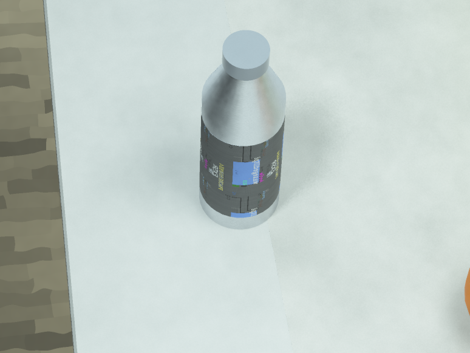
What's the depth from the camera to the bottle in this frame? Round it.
about 171 cm

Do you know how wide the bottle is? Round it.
about 5 cm

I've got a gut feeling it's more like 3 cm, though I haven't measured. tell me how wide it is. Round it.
about 5 cm

